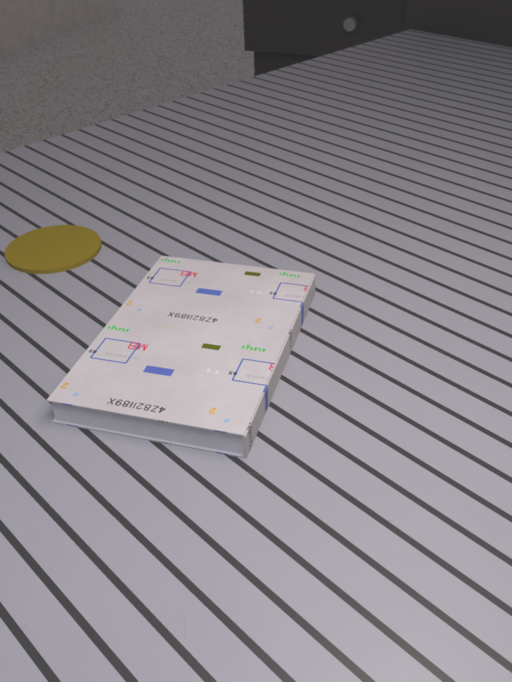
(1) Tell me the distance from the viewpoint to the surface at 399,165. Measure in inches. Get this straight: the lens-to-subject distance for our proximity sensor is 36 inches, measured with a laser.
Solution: 31
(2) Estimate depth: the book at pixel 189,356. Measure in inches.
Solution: 19
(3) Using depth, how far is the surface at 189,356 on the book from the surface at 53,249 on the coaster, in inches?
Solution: 9
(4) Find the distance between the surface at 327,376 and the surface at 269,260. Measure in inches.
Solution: 7
